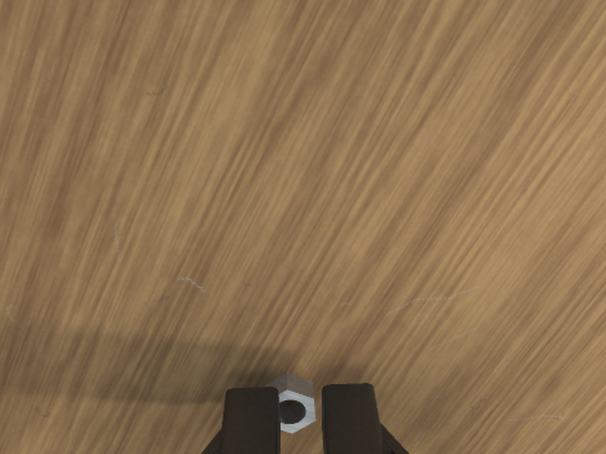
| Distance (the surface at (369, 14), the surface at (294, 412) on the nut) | 0.075 meters |
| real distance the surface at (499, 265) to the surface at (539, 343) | 0.021 meters |
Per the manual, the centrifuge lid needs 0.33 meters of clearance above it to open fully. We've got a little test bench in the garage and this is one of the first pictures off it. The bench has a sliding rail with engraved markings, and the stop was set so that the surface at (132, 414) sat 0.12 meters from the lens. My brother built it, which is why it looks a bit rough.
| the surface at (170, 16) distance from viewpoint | 0.087 meters |
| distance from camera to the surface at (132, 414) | 0.12 meters |
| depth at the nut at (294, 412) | 0.119 meters |
